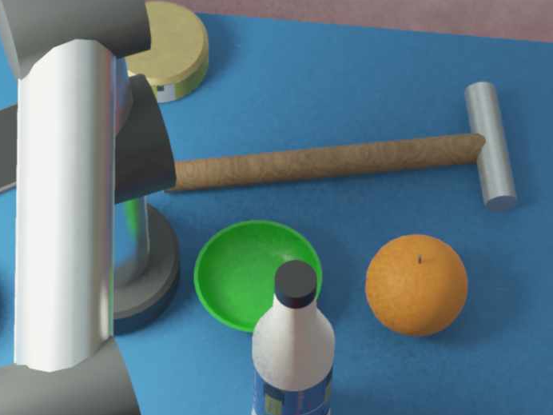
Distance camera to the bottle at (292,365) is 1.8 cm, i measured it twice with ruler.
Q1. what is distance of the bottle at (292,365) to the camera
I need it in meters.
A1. It looks closer to 1.82 metres, so I'd double-check that 1.8 cm.

